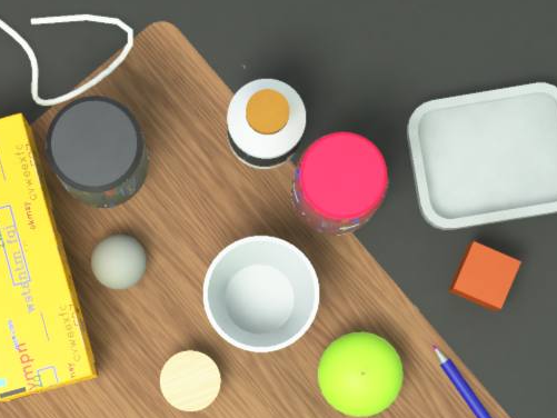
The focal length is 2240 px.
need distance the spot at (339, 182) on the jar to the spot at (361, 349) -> 0.13 m
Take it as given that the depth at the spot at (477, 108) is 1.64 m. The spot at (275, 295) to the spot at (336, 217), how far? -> 0.13 m
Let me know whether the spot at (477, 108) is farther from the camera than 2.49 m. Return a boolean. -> false
